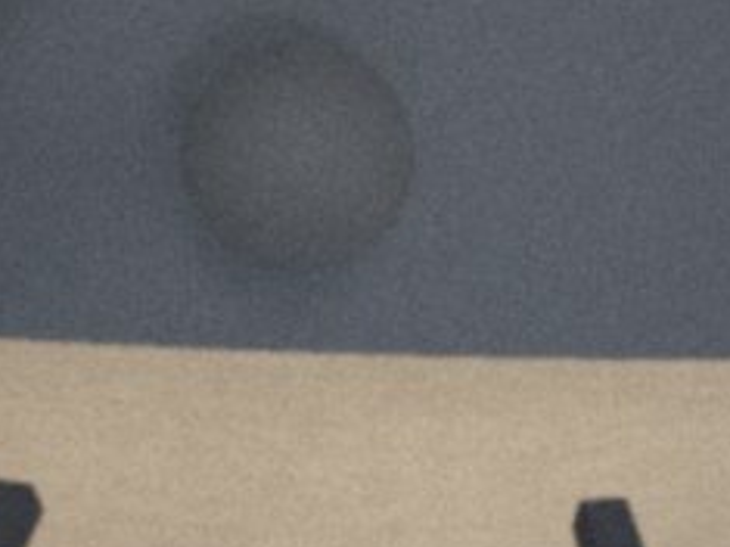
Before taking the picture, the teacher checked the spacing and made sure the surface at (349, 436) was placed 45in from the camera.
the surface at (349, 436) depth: 45in
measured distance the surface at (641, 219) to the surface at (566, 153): 1.7in
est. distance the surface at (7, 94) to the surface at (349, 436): 41in
